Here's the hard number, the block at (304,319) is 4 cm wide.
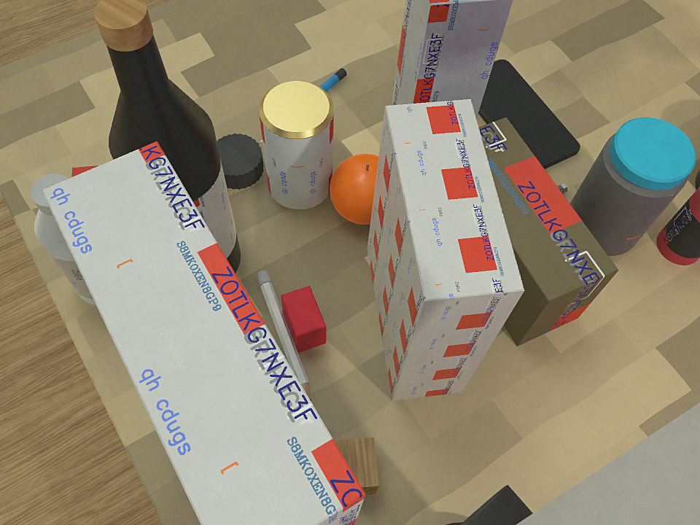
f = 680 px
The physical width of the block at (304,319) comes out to 4 cm.
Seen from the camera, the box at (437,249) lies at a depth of 57 cm.
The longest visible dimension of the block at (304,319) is 7 cm.
